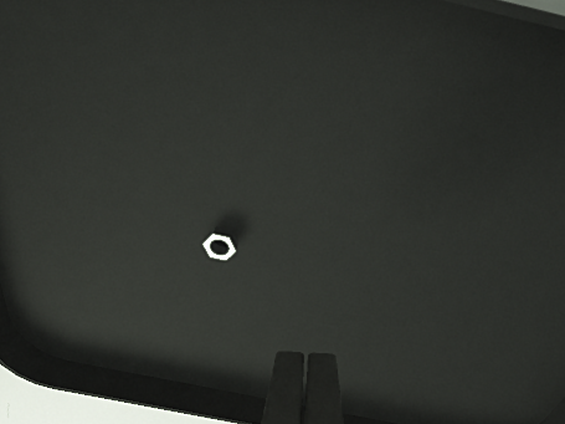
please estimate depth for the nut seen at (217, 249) 15 centimetres
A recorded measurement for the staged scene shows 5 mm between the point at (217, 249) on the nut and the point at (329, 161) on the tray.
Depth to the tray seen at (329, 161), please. 13 centimetres
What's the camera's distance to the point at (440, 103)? 11.7 centimetres
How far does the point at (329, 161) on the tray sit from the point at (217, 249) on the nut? It looks closer to 5 centimetres, so I'd double-check that 5 mm.
